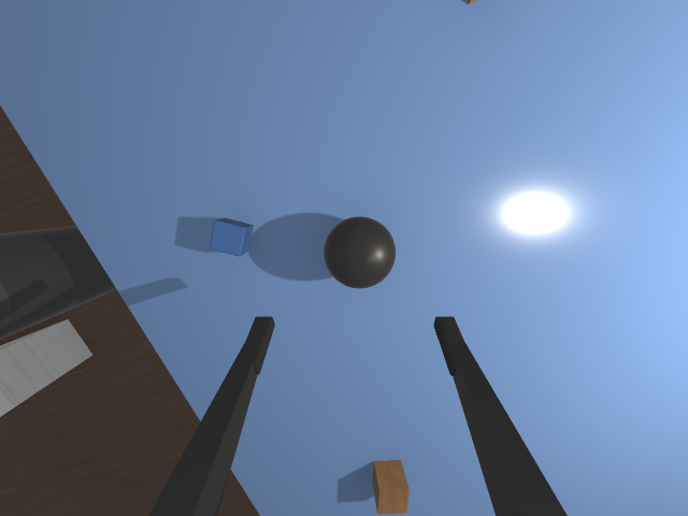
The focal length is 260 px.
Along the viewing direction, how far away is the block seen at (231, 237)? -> 202 mm
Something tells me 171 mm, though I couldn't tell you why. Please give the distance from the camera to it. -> 202 mm
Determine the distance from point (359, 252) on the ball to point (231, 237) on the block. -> 101 mm
